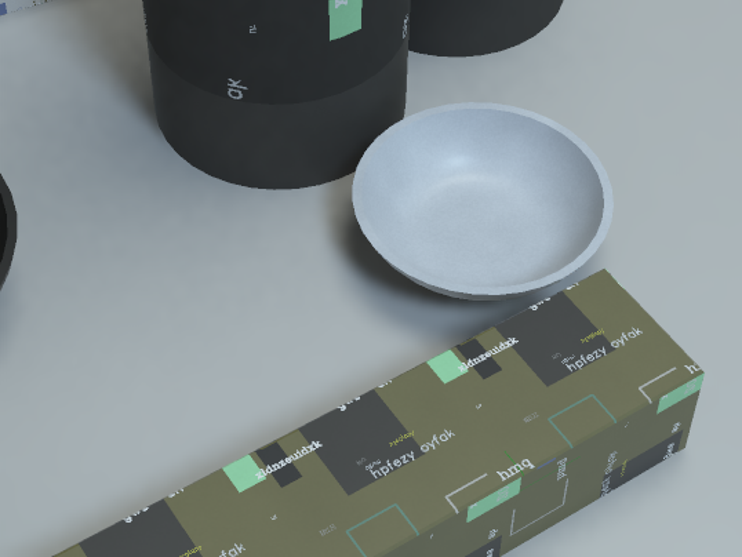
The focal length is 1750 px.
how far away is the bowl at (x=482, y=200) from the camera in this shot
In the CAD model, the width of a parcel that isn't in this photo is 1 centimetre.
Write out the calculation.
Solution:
Physical size ≈ 8.3 cm
Opposite edges: (353, 201), (613, 201)
Size in pixels = 613 - 353 = 260 px
Distance = focal length × physical size / size in pixels = 1750 × 8.3 / 260 = 55.9 cm
